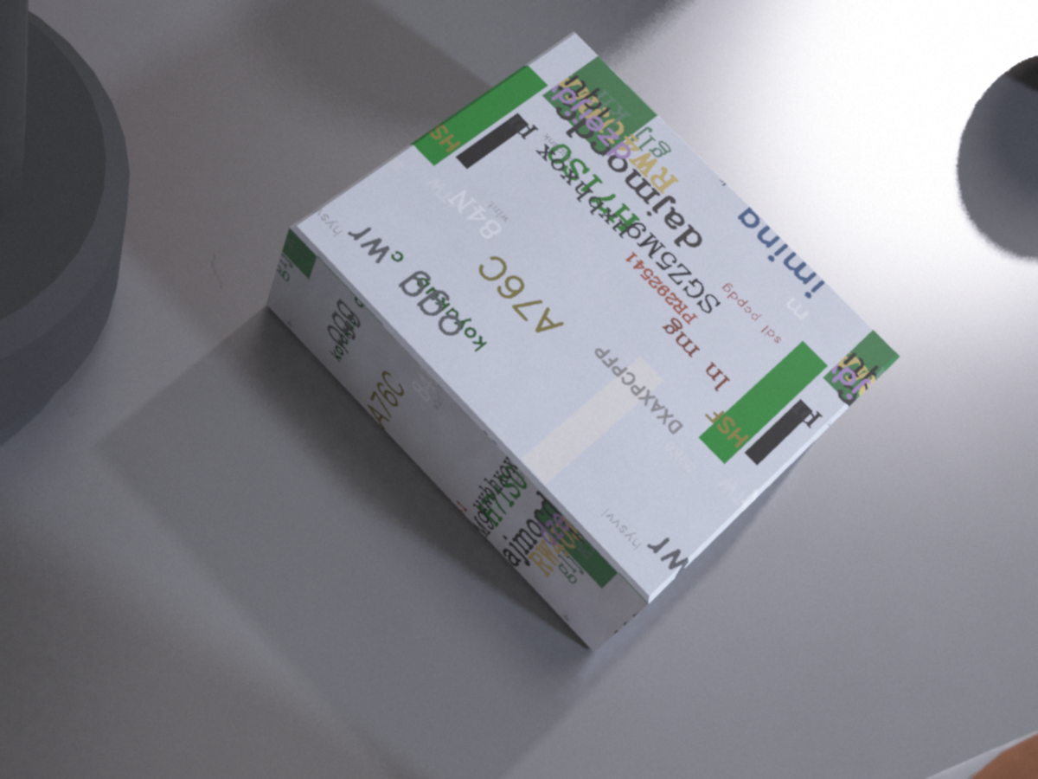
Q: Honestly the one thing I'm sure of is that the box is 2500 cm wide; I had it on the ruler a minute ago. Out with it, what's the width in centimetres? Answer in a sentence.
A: Roughly 8.7 cm. The 2500 cm figure must have the wrong number or unit.
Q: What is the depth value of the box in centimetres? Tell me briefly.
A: Looks like 28.2 cm.
